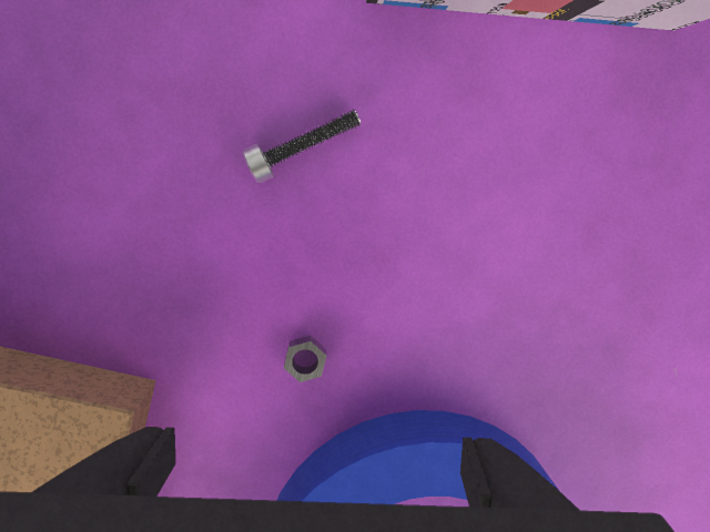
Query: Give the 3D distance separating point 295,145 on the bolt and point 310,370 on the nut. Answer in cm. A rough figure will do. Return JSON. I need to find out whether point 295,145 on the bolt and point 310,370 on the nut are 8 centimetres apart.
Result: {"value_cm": 7}
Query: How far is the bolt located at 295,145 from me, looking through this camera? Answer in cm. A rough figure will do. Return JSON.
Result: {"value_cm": 18}
